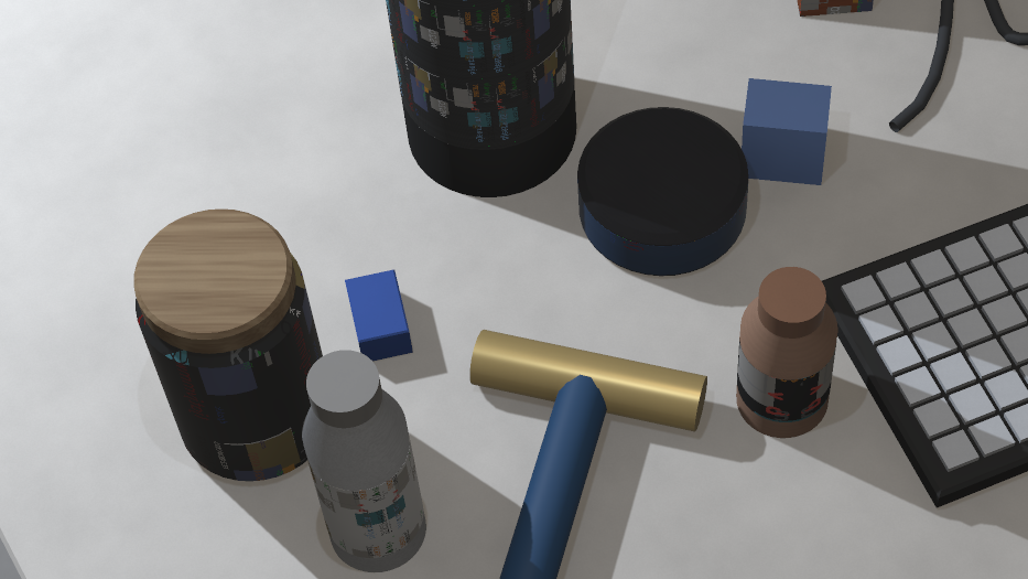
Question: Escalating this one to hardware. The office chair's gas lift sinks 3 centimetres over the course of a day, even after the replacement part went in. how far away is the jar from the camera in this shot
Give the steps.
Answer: Real size: about 7.1 cm
Endpoints: (158, 373), (312, 316)
Size in pixels = sqrt((312 - 158)^2 + (373 - 316)^2) = 164 px
Focal length: about 2150 px
Depth = focal length * real size / size in pixels = 2150 * 7.1 / 164 = 93.1 cm
